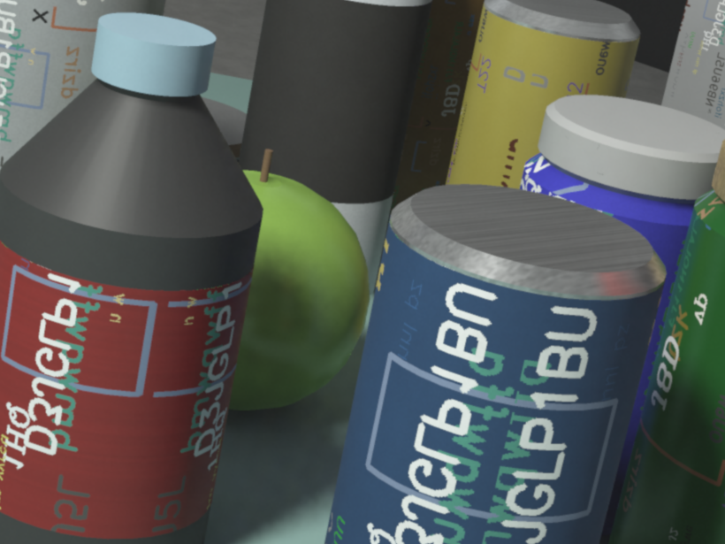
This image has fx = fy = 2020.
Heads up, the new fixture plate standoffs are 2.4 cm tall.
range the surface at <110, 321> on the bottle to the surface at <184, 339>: 2 cm
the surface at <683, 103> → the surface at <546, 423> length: 26 cm
